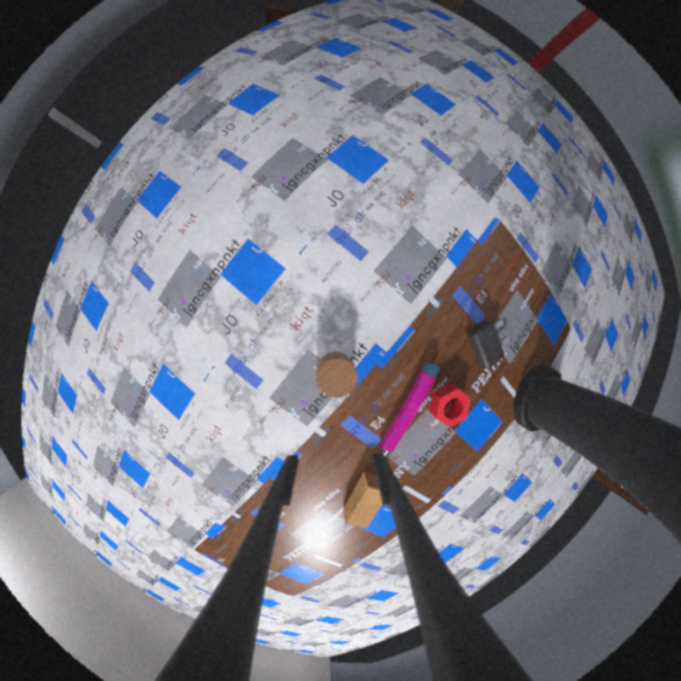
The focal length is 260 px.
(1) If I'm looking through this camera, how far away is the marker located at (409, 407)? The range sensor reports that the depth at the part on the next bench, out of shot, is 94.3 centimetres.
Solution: 24.6 centimetres
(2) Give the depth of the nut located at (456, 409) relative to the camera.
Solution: 25.8 centimetres
